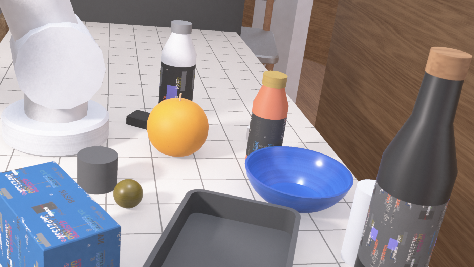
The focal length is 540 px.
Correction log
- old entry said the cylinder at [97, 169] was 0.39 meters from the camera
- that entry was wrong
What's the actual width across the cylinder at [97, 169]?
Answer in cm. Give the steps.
Distance ≈ 59.4 cm
Endpoints: (77, 169), (117, 170)
Apparent size = √((117 - 77)² + (170 - 169)²) = 40 px
True size = distance × apparent size / focal length = 59.4 × 40 / 540 = 4.4 cm
